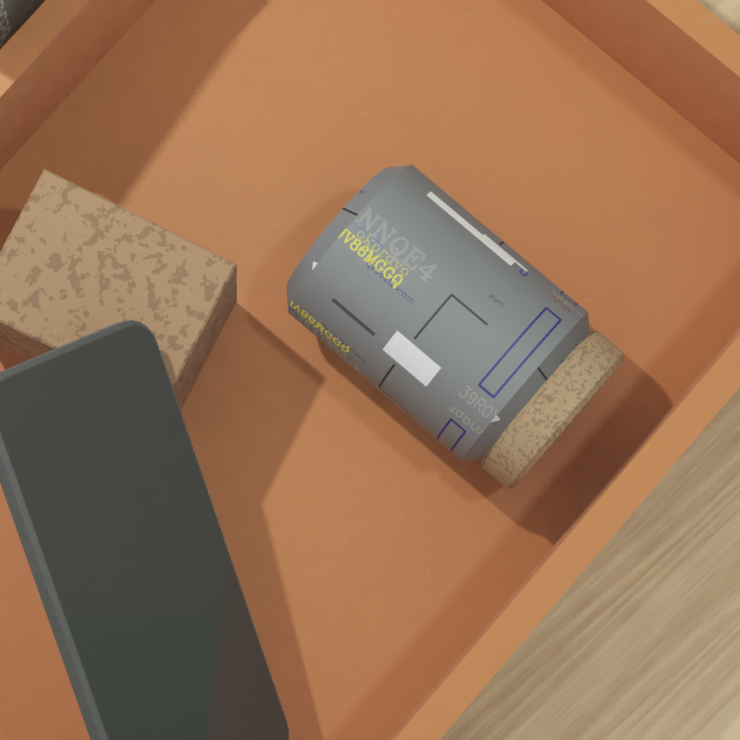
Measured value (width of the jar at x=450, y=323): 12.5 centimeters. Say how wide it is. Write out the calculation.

Physical size = 12.5 cm, as given
There's nothing to calculate: the width is 12.5 cm.
